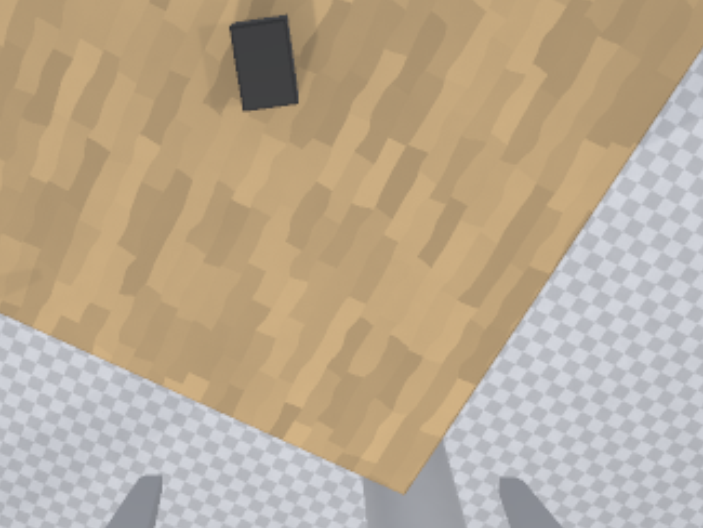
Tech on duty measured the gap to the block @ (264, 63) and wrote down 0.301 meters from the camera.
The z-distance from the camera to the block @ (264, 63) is 0.301 meters.
